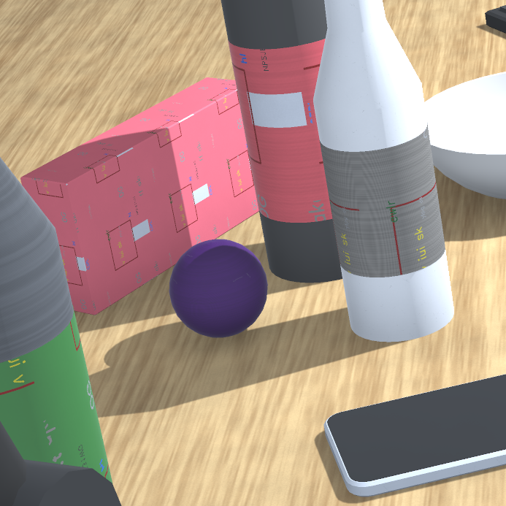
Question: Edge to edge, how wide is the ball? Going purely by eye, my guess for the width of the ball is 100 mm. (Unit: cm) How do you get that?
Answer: Depth: about 109.4 cm
Edge pixels: (169, 288), (266, 288)
Span in pixels = 266 - 169 = 97 px
Focal length: about 1920 px
Physical span = depth * span in pixels / focal length = 109.4 * 97 / 1920 = 5.5 cm
